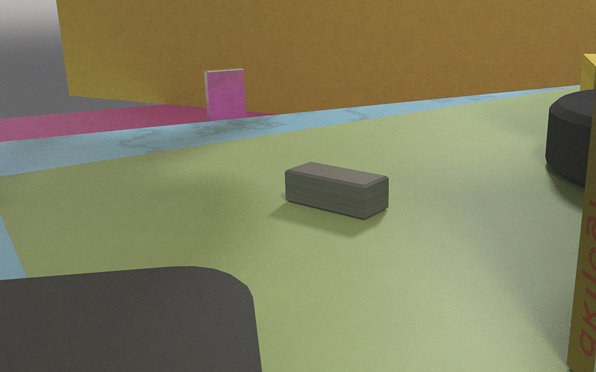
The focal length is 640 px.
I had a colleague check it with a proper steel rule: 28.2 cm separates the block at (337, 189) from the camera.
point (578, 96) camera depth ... 35.5 cm.
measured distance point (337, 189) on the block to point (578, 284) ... 13.6 cm.
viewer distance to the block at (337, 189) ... 28.2 cm.
